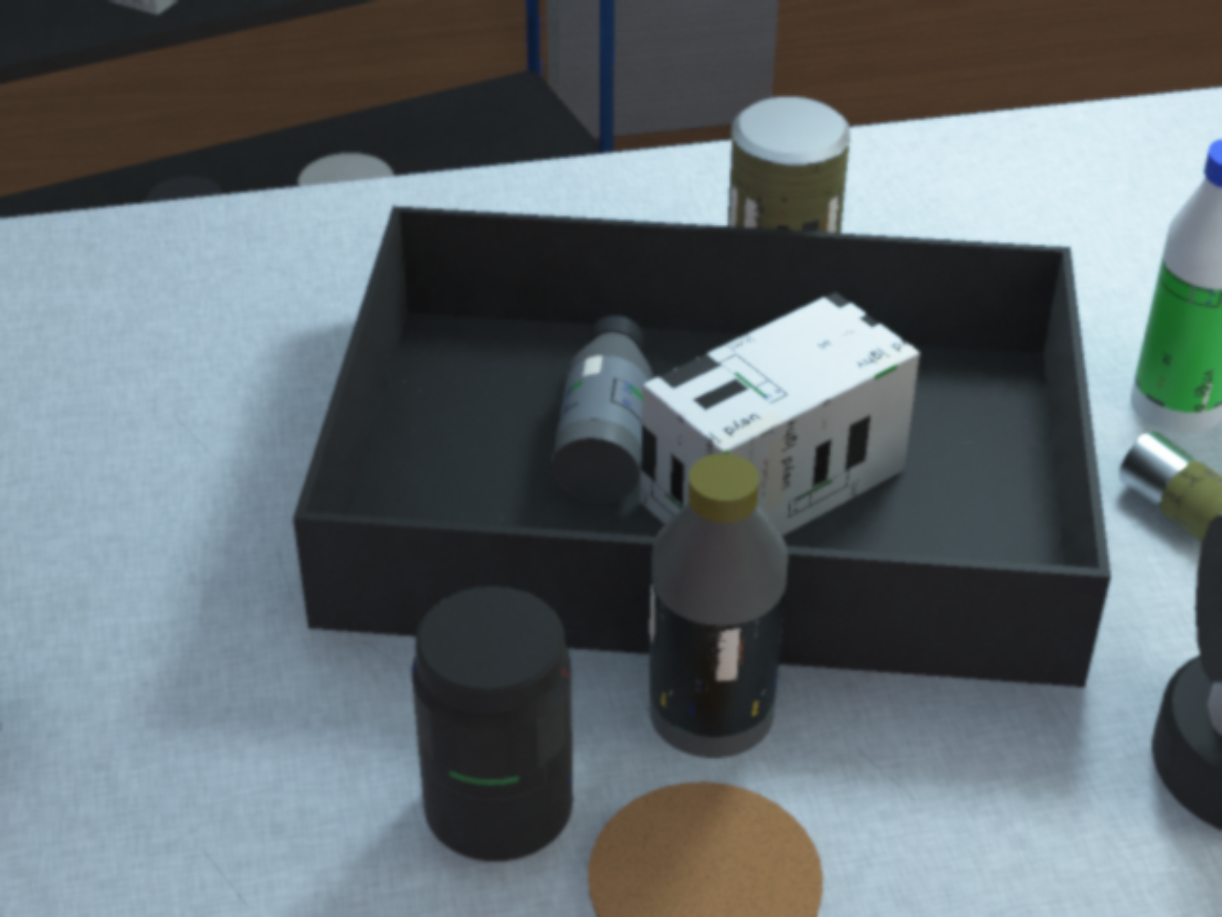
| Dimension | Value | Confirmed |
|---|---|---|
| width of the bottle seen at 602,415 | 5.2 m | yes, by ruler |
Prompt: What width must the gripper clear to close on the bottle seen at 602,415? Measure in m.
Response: Roughly 0.04 m. The 5.2 m figure must have the wrong number or unit.

